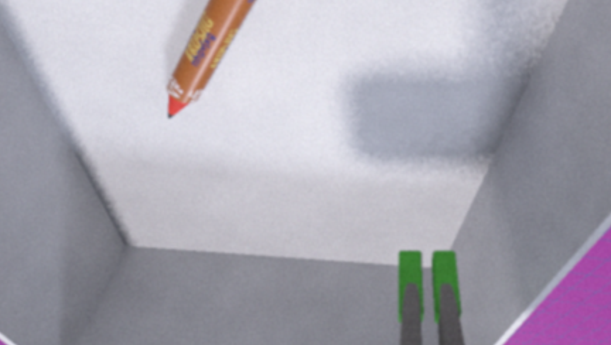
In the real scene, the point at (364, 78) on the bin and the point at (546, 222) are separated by 83 mm, point to point.
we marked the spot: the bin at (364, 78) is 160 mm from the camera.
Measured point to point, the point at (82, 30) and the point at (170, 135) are 53 mm apart.
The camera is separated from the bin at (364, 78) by 160 mm.
